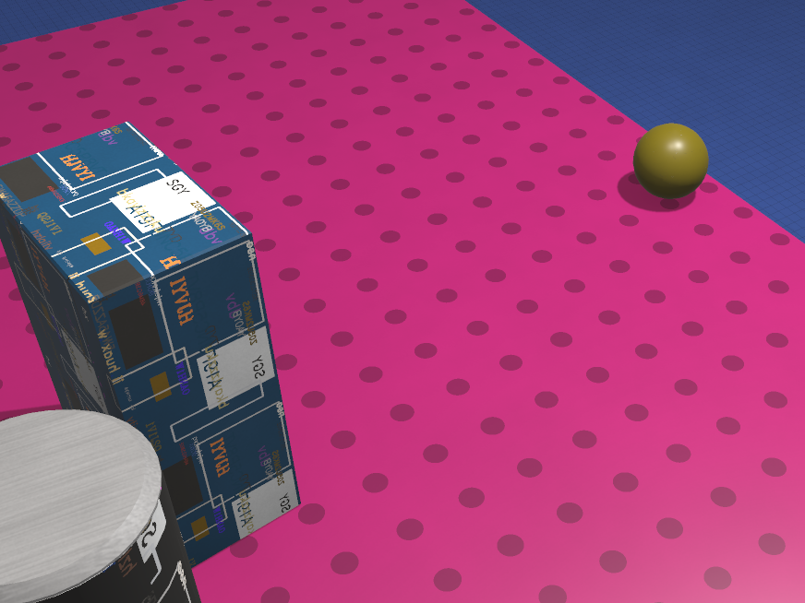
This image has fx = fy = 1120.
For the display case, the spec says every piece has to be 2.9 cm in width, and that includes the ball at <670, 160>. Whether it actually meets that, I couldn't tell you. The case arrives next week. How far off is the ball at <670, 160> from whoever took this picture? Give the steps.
True span ~ 4.1 cm
Endpoints: (633, 161), (708, 161)
Apparent span = 708 - 633 = 75 px
Depth = focal length * true span / apparent span = 1120 * 4.1 / 75 = 61.2 cm
